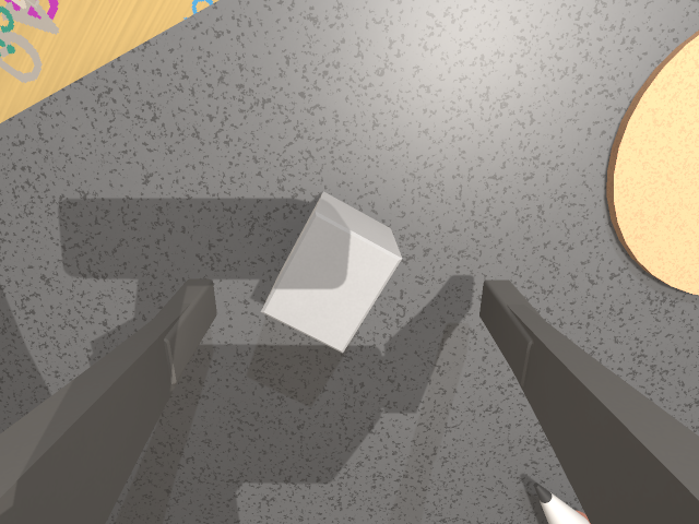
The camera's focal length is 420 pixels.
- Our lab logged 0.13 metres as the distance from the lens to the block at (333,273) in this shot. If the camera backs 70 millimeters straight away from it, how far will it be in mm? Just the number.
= 200
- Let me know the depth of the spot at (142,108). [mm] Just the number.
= 154
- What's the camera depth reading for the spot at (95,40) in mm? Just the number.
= 148
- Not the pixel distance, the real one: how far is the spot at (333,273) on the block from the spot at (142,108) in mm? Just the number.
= 96
